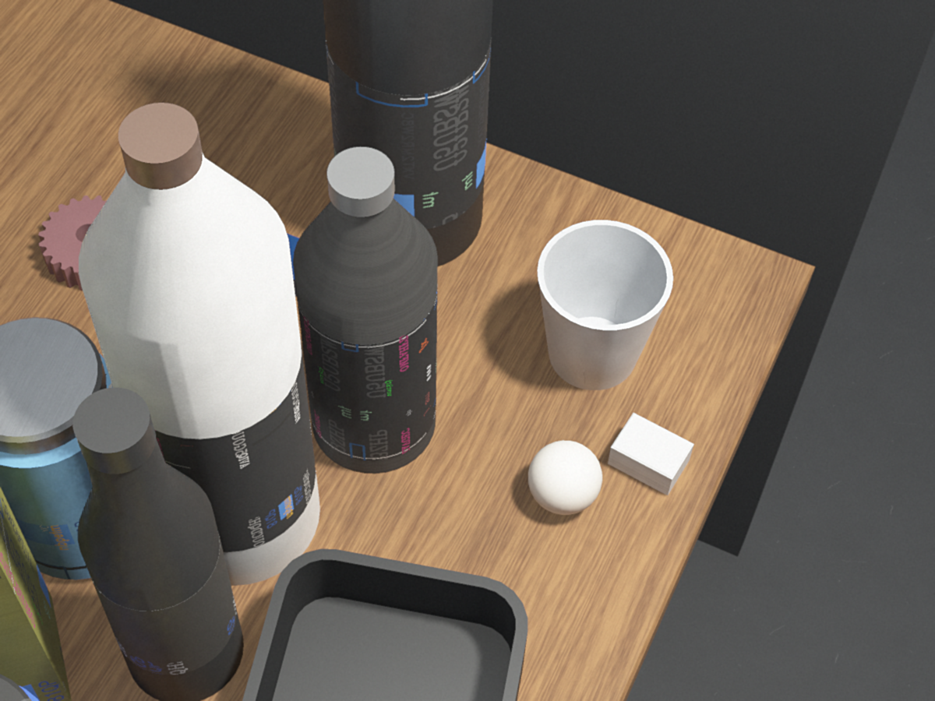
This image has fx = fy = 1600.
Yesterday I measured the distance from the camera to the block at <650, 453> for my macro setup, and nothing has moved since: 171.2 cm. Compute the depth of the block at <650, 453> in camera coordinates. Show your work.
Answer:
Depth = 171.2 cm (your figure)
No estimate is needed, so the answer is 171.2 cm.
